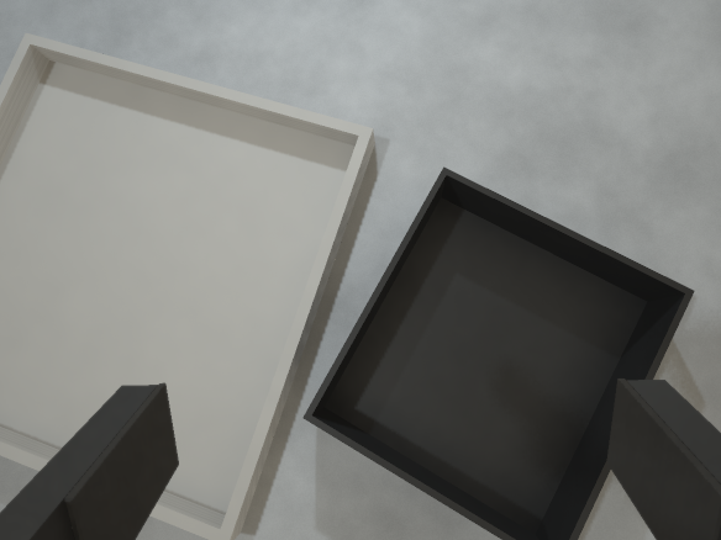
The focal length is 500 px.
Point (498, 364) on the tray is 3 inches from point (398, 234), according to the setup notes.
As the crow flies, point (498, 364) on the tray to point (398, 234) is 3 inches.
